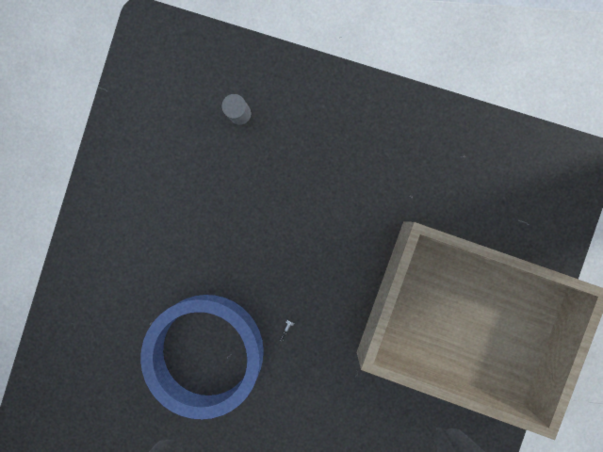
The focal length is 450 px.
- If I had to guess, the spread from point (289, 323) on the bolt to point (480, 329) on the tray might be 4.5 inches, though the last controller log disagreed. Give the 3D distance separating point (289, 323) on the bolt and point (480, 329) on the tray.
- 6.1 inches
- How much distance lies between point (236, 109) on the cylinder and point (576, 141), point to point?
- 10.8 inches
